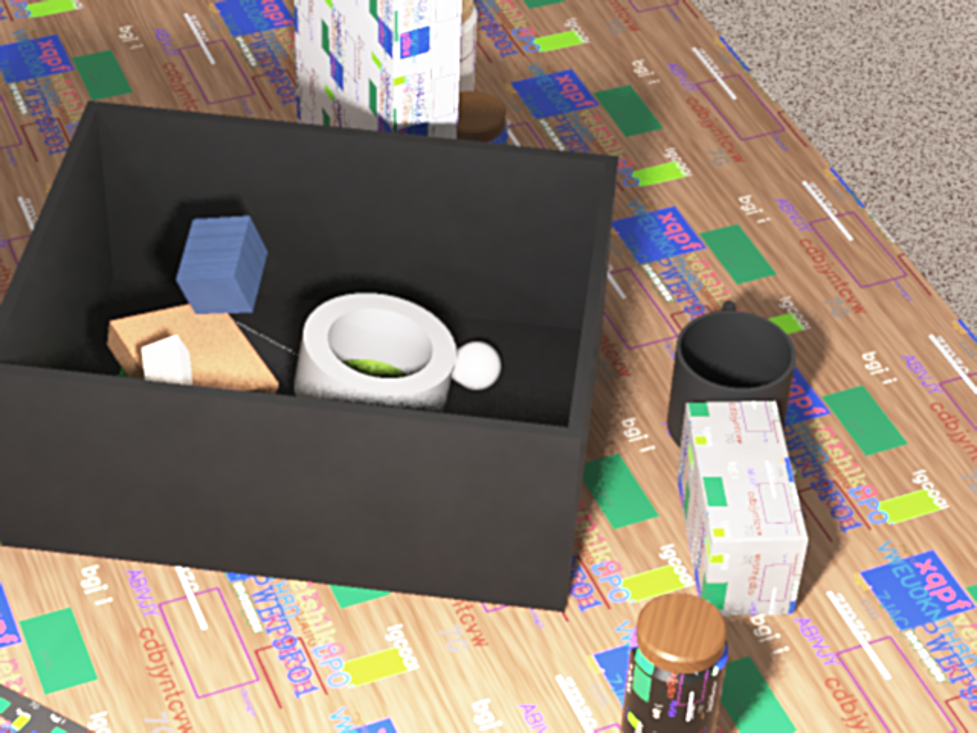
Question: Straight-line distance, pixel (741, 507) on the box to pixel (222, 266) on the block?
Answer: Approximately 0.4 metres.

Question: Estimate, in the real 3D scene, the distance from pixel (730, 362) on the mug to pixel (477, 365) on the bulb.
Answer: Approximately 0.19 metres.

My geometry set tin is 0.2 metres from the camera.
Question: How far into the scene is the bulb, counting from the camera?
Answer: Approximately 1.71 metres.

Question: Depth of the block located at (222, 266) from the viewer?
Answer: Approximately 1.62 metres.

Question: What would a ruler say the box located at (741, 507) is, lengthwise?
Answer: Approximately 0.15 metres.

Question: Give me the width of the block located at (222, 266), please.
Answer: Approximately 0.06 metres.

